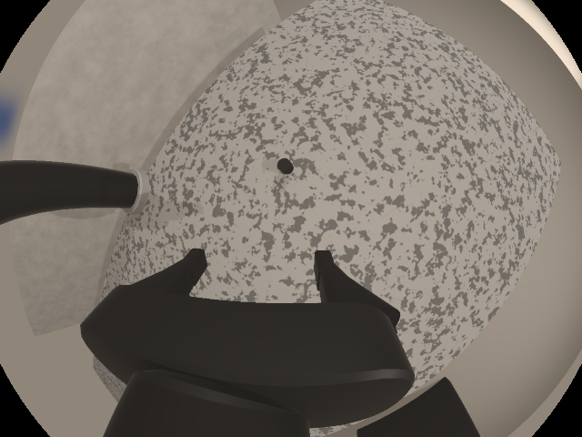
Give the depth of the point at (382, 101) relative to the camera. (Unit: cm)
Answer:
21.7 centimetres
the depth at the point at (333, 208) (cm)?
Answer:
23.2 centimetres
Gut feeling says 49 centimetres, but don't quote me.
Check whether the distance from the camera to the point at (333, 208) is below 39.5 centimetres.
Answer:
yes
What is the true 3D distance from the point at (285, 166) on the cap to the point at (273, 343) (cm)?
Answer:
21 centimetres
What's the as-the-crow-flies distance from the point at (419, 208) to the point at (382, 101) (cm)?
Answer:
14.6 centimetres
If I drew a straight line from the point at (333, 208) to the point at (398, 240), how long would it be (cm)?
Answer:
8.7 centimetres
